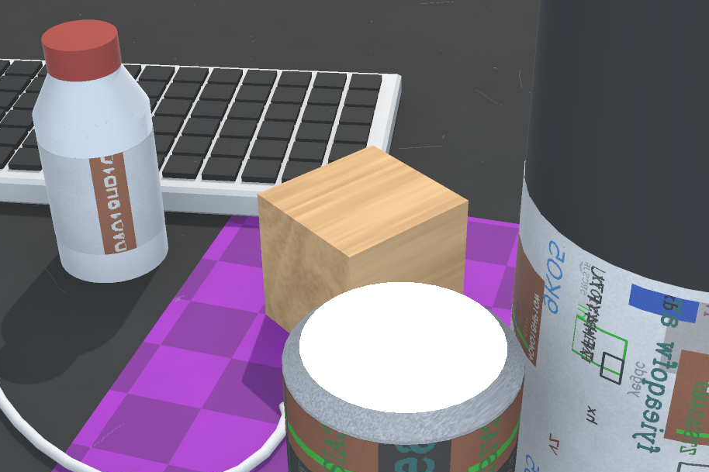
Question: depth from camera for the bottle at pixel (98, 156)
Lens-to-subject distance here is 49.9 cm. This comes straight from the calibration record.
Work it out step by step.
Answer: Distance from the camera = 49.9 cm, as given
No estimate is needed, so the answer is 49.9 cm.
